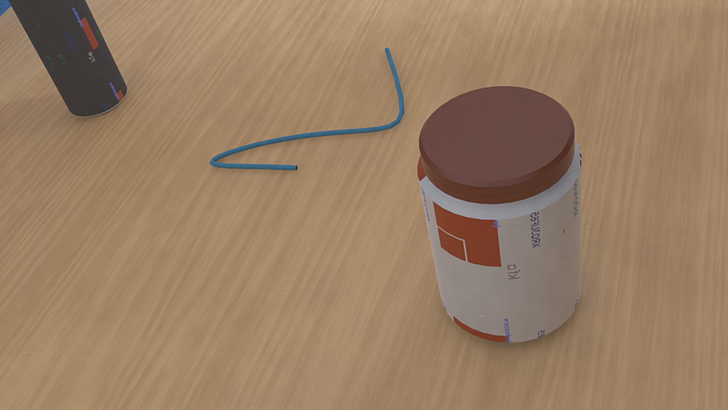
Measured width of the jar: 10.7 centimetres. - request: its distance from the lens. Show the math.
Physical size ≈ 10.7 cm (given)
Endpoints: (425, 214), (581, 214)
Apparent size = 581 - 425 = 156 px
Focal length ≈ 800 px
Depth = focal length × physical size / apparent size = 800 × 10.7 / 156 = 54.9 cm
